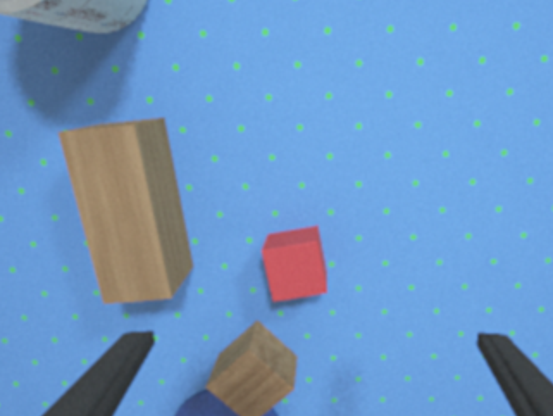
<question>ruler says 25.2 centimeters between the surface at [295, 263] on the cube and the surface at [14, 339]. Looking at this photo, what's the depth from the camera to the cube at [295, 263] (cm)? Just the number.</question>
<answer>33</answer>
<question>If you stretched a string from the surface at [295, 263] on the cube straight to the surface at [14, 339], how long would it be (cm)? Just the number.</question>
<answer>25.2</answer>
